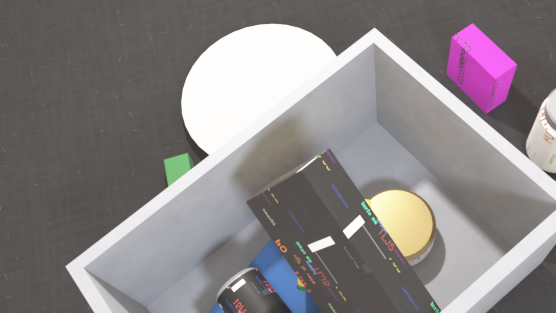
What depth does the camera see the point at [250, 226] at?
74.5 centimeters

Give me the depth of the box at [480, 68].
70.8 centimeters

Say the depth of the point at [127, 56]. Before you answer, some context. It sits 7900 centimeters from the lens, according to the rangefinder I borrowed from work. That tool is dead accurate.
It looks closer to 89 centimeters, so I'd double-check that 7900 centimeters.

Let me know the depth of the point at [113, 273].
61.7 centimeters

